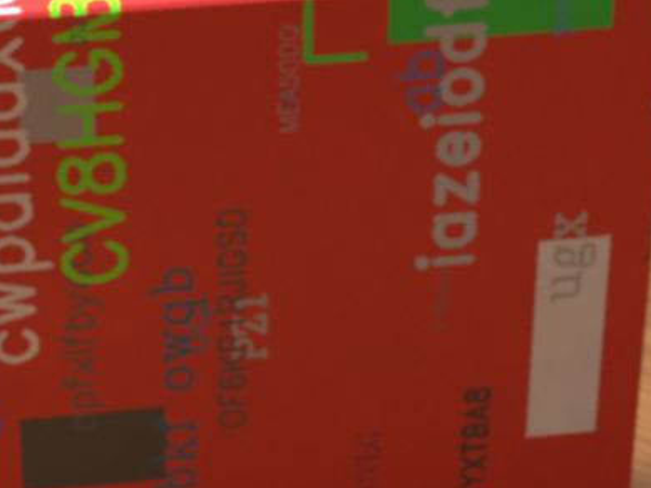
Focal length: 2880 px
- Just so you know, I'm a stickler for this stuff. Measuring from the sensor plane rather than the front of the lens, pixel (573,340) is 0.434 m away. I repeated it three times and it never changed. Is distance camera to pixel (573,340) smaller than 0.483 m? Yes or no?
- Yes.
